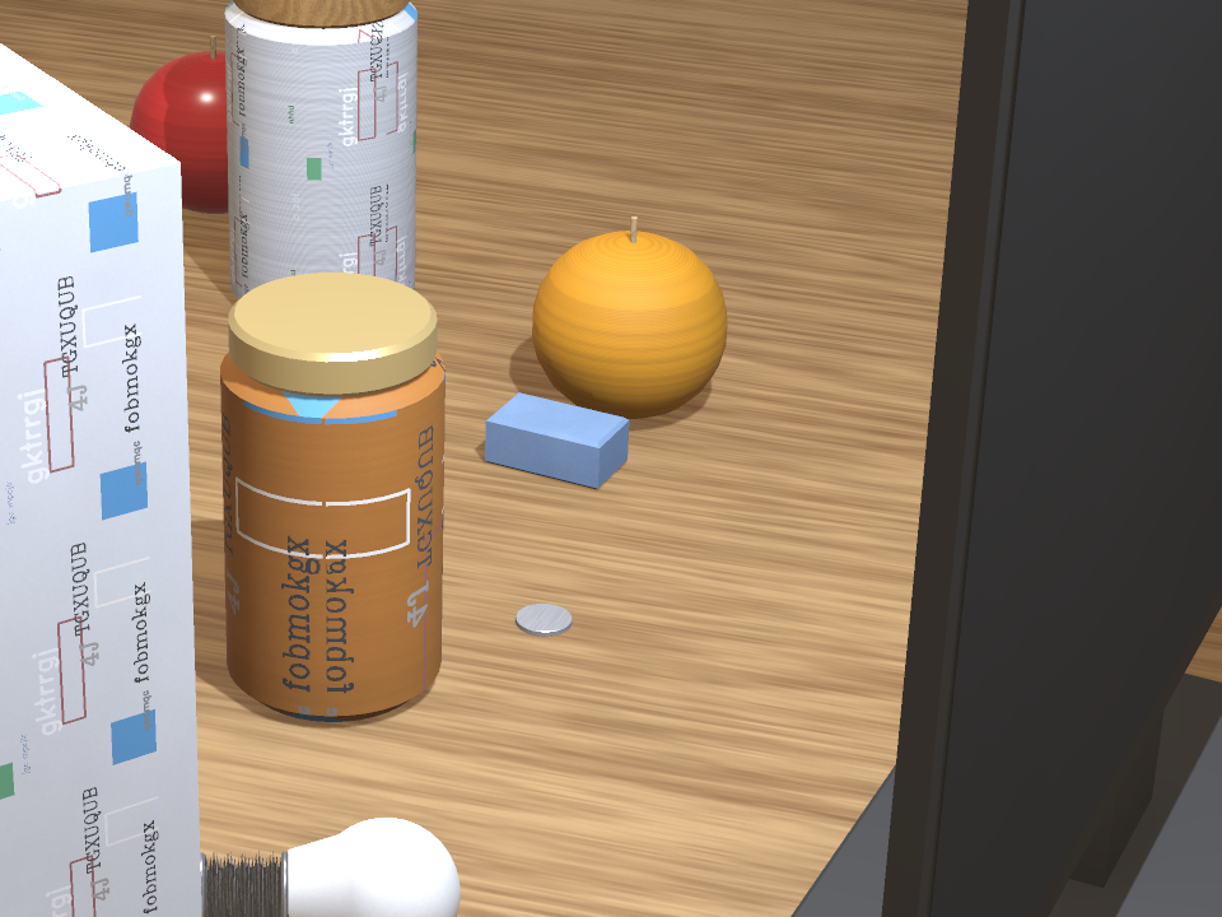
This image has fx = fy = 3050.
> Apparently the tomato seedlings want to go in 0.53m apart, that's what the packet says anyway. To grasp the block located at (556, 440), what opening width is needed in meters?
Around 0.029 m
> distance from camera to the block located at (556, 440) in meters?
Around 1.157 m
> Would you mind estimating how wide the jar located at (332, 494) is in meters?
Around 0.071 m
